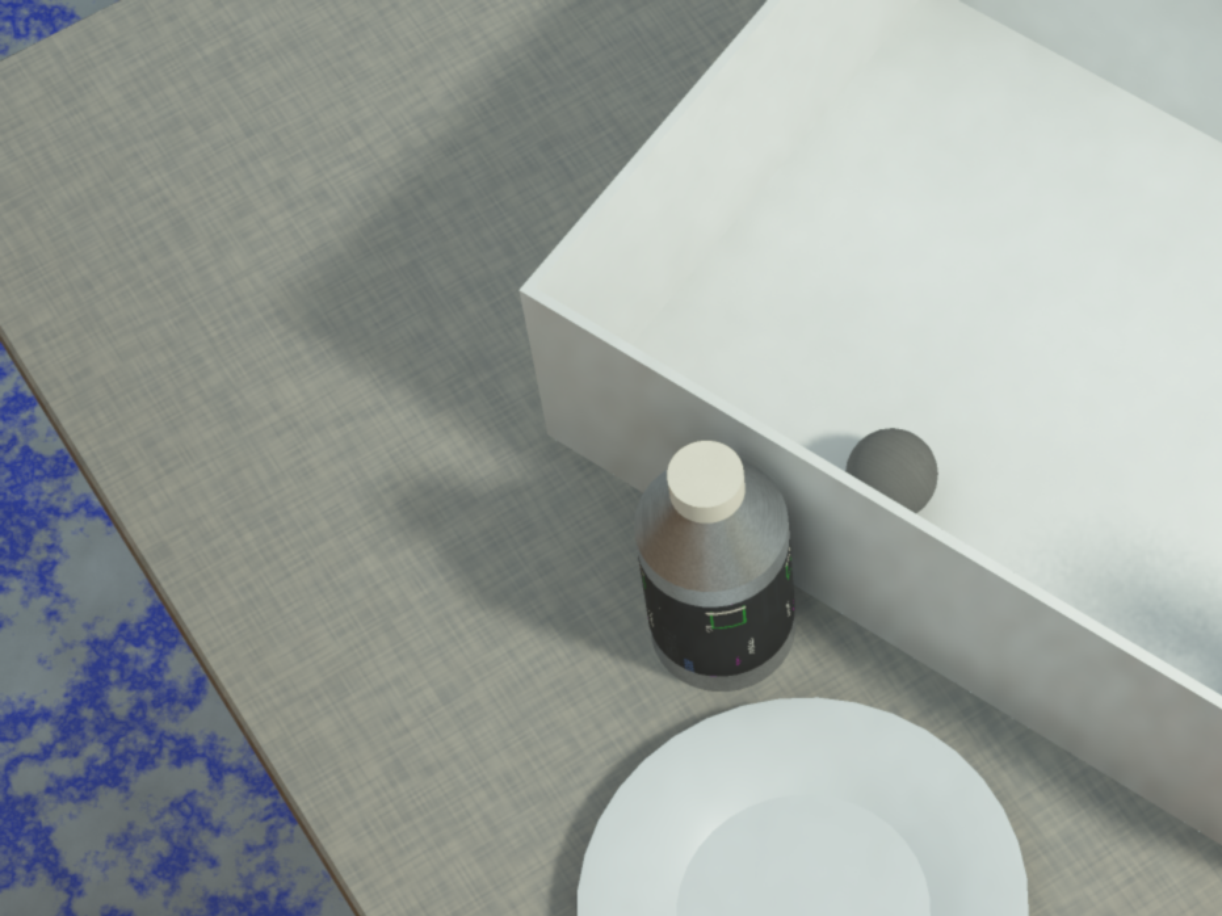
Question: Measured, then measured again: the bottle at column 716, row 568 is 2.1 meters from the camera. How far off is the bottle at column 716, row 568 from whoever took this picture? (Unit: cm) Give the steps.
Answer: Depth = 210.0 cm (from the question)
There's nothing to calculate: the depth is 210.0 cm.
